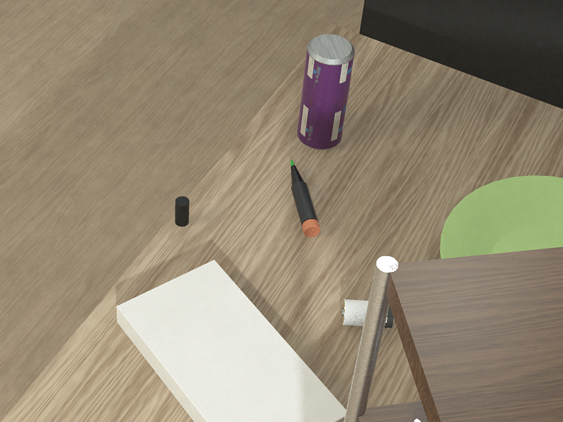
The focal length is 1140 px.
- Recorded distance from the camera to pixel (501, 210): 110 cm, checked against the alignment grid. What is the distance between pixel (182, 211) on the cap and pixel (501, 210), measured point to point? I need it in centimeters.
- 30.7cm.
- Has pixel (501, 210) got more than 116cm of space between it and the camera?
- No.
